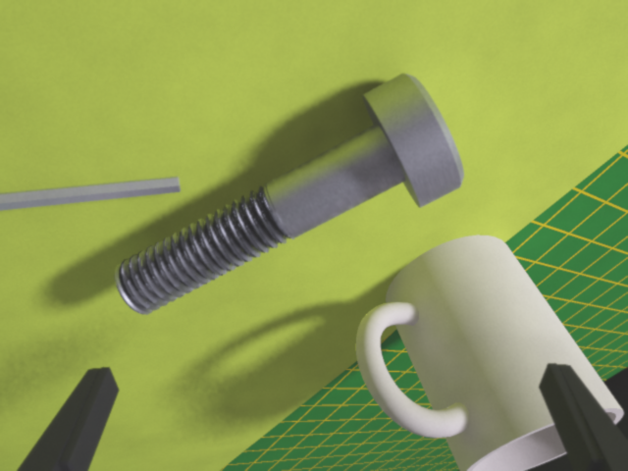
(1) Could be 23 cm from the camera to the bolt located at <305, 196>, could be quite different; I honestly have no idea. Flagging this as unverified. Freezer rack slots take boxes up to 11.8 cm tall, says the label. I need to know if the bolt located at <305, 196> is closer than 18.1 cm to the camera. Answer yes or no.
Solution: yes
